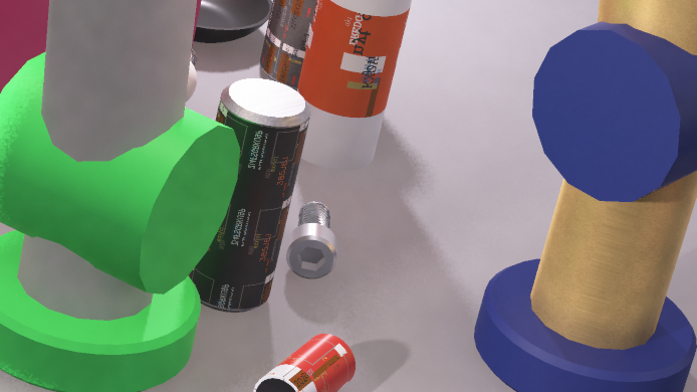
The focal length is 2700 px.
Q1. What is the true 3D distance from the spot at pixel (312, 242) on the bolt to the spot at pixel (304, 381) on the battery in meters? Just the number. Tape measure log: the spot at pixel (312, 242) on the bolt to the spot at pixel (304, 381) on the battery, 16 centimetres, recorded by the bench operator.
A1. 0.16

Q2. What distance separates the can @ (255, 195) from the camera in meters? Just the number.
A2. 1.56

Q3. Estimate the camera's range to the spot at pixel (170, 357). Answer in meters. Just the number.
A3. 1.51

